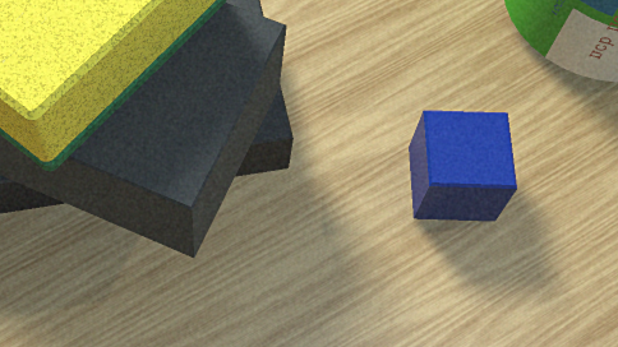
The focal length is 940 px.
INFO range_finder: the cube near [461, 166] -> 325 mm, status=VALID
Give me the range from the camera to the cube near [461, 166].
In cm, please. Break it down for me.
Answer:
Depth = 32.5 cm (from the question)
So the depth is 32.5 cm.
